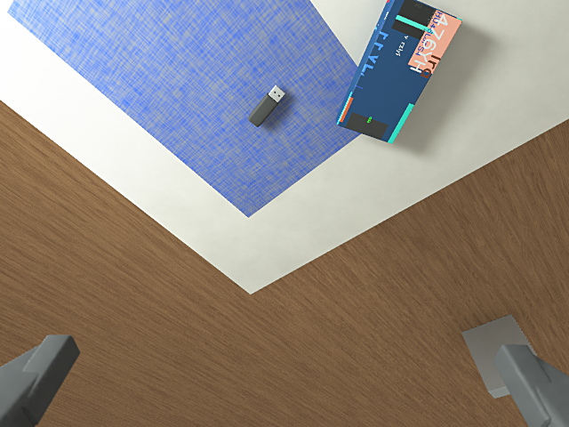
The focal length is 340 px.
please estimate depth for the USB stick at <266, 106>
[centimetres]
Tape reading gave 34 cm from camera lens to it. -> The depth is 34 cm.
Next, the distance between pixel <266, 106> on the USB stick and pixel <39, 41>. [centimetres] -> 22 cm
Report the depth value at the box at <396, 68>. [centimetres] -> Depth: 30.5 cm.
